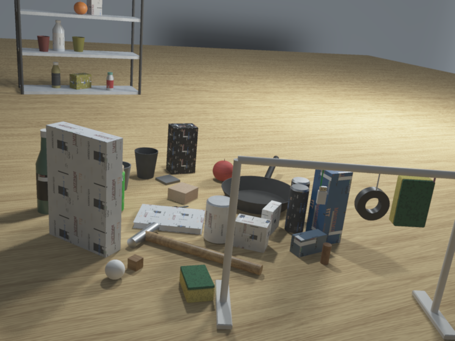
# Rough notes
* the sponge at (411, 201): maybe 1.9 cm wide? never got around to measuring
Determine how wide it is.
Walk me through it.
Depth ≈ 97.5 cm
Edges: (393, 197), (429, 205)
Apparent span = √((429 − 393)² + (205 − 197)²) = 37 px
Focal length ≈ 490 px
Physical span = depth × apparent span ÷ focal length = 97.5 × 37 ÷ 490 = 7.4 cm
